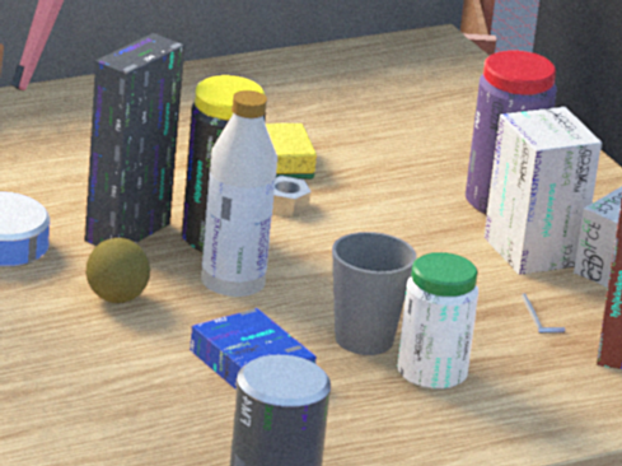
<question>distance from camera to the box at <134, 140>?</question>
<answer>approximately 9.6 ft</answer>
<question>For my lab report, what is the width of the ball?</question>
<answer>approximately 0.2 ft</answer>
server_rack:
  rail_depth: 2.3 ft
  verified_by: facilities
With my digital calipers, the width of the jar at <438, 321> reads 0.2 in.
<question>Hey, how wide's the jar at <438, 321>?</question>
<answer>It looks closer to 0.2 ft, so I'd double-check that 0.2 in.</answer>
